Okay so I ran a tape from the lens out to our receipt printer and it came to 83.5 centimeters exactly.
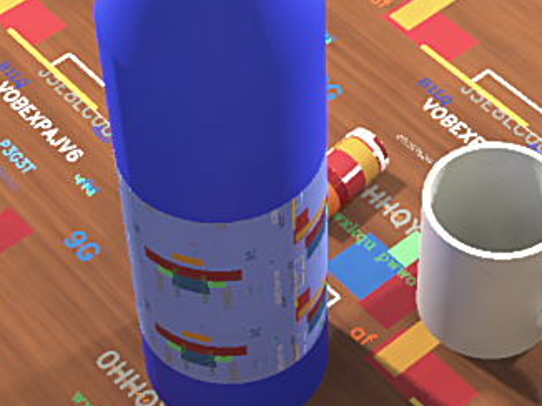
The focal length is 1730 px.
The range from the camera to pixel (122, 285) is 86.2 centimeters.
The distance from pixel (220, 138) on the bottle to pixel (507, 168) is 21.6 centimeters.
